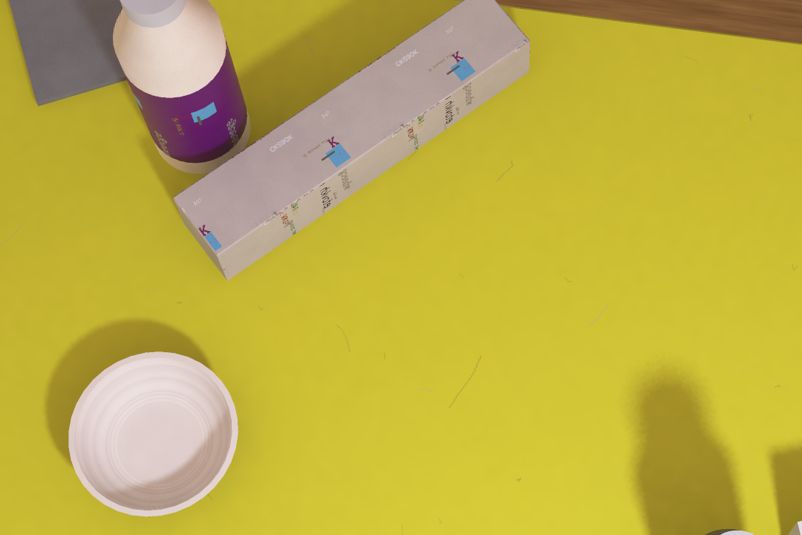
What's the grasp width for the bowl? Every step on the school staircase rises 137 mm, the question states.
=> 83 mm wide.
